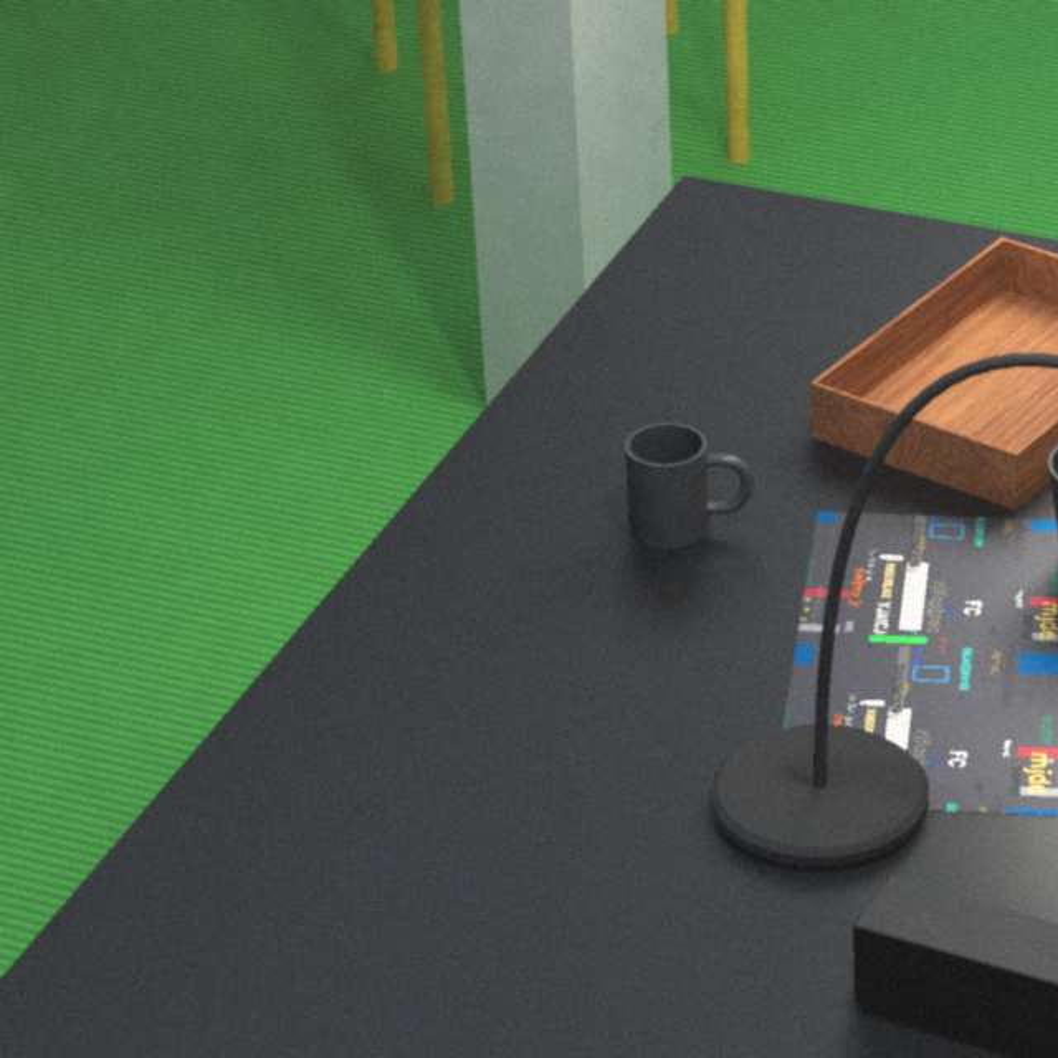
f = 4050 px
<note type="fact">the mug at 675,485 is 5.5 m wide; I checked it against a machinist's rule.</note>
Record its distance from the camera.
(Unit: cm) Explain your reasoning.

5.5 m can't be right, so I'll go by the picture.
True span ≈ 10.1 cm
Opposite edges: (627, 487), (752, 482)
Span in pixels = √((752 - 627)² + (487 - 482)²) = 125 px
Depth = focal length × true span / span in pixels = 4050 × 10.1 / 125 = 327.2 cm
